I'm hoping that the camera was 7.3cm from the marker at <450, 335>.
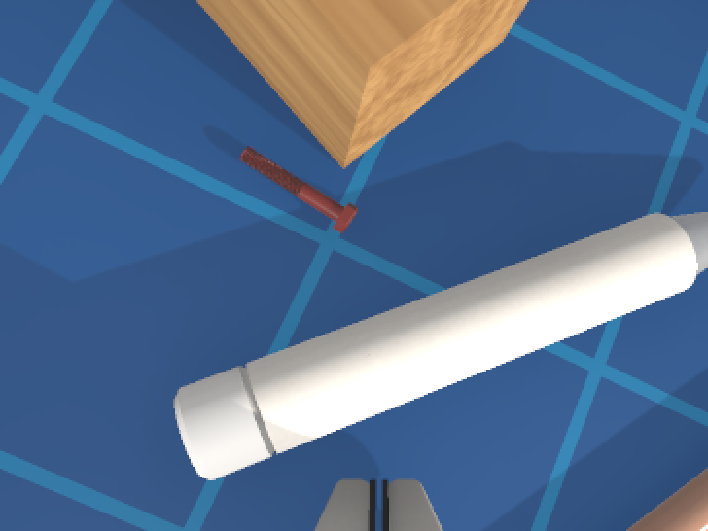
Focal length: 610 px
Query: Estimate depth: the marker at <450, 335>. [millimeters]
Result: roughly 92 millimeters
